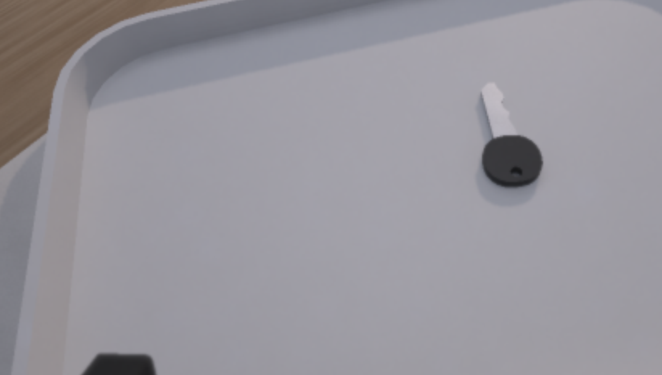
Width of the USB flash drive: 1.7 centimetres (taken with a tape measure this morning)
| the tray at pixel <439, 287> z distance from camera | 15.2 centimetres |
